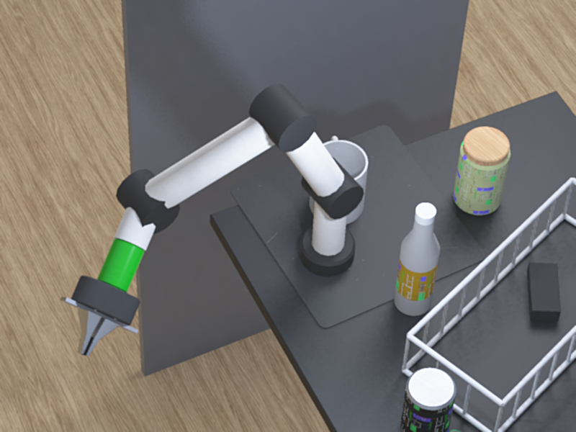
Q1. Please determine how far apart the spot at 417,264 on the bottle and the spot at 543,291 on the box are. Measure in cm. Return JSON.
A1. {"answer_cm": 24}

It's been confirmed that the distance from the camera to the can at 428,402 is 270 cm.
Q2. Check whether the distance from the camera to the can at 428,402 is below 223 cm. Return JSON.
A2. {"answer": false}

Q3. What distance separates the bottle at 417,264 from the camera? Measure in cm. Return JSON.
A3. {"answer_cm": 282}

